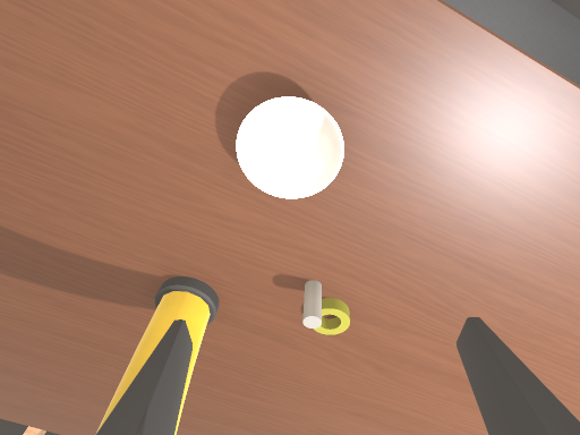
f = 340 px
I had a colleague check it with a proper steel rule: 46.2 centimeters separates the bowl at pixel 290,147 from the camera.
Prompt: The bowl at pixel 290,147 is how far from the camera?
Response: 46.2 centimeters.

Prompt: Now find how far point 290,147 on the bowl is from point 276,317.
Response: 36.4 centimeters.

